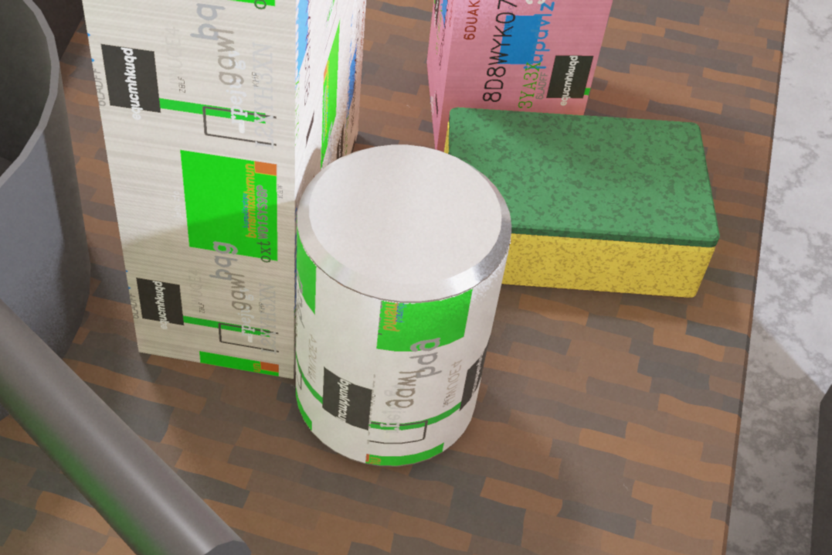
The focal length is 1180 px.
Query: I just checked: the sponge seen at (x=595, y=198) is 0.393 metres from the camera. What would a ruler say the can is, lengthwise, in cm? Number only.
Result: 9.6
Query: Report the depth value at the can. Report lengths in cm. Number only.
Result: 29.9
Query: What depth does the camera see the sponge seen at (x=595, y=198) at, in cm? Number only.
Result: 39.3
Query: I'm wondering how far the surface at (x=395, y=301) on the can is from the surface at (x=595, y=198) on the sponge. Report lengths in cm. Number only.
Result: 12.5
